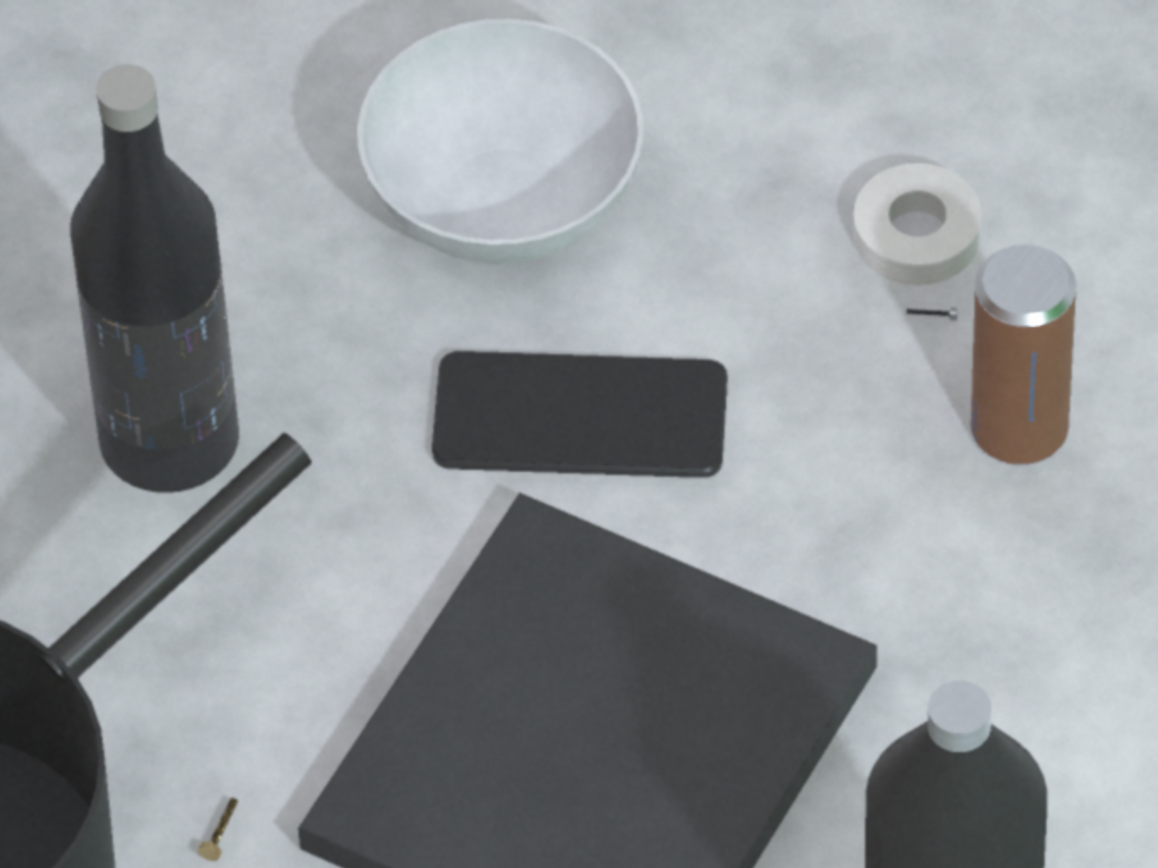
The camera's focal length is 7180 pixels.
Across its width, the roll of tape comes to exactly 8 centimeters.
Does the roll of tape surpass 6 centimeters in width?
yes
